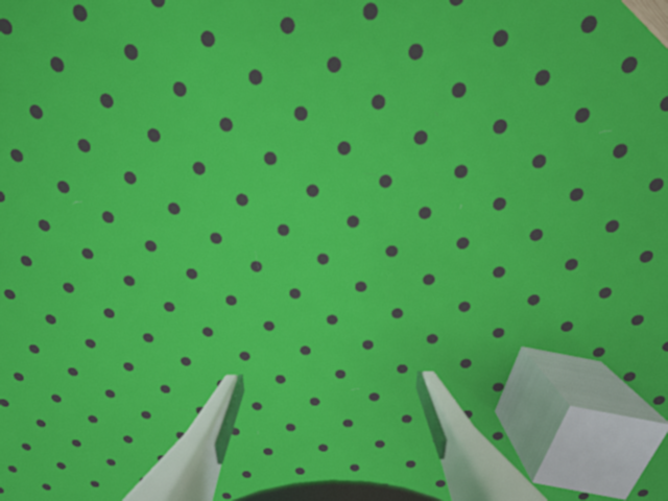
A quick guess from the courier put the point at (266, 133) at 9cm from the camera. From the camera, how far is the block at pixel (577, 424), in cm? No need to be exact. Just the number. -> 16
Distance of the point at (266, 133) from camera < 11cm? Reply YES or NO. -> NO
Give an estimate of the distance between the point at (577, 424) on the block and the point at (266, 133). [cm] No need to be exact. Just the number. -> 20
